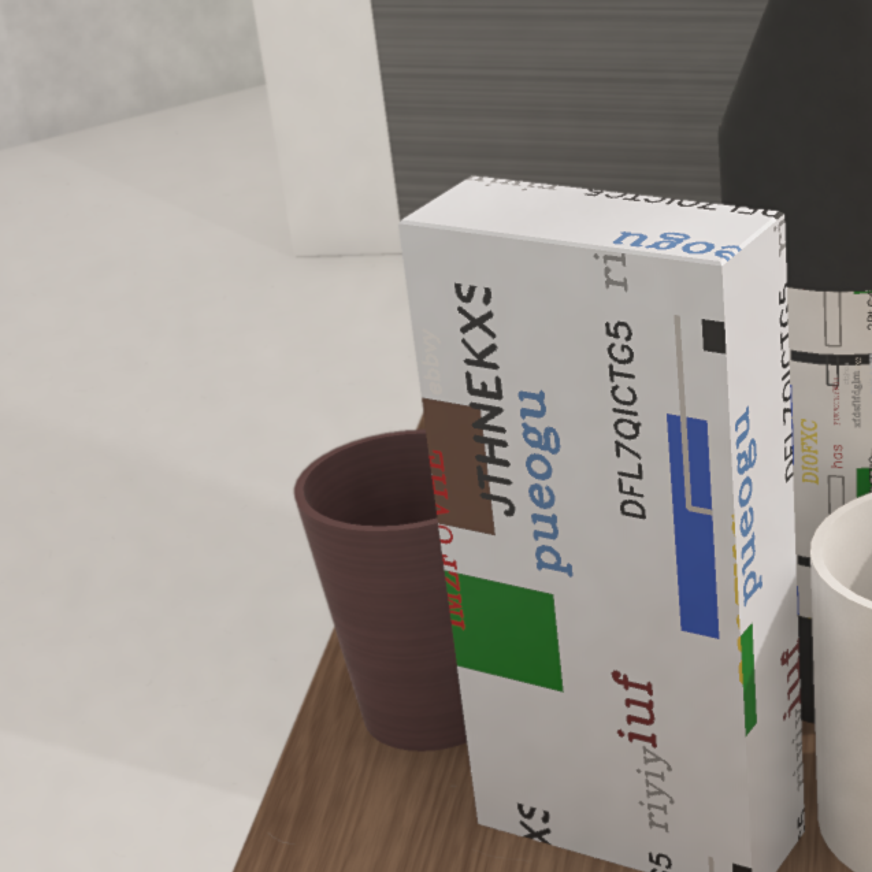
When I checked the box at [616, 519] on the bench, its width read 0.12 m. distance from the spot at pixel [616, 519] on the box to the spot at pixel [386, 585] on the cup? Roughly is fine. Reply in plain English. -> Measured in 3D, the distance from the spot at pixel [616, 519] on the box to the spot at pixel [386, 585] on the cup is 0.13 m.
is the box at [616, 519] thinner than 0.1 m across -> no
